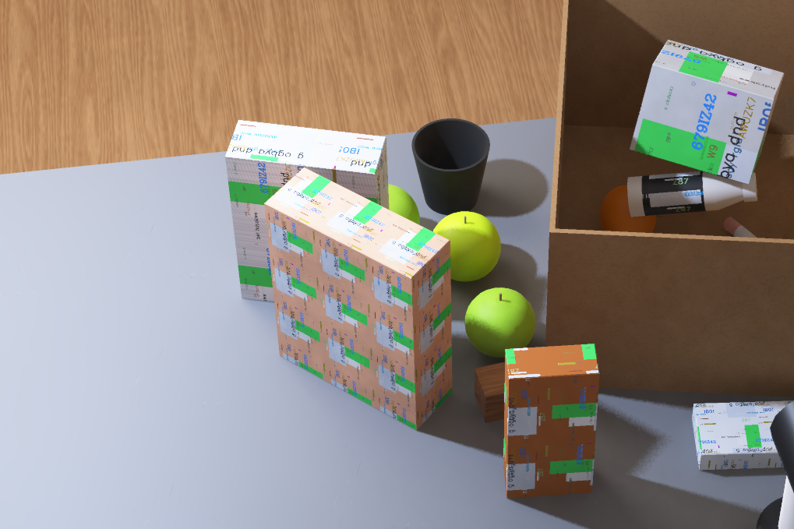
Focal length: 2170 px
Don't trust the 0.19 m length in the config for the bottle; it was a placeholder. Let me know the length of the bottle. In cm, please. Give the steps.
Depth ≈ 226.3 cm
Opposite edges: (628, 197), (756, 186)
Span in the image = √((756 - 628)² + (197 - 186)²) = 128 px
Real span = depth · span in the image / focal length = 226.3 · 128 / 2170 = 13.3 cm
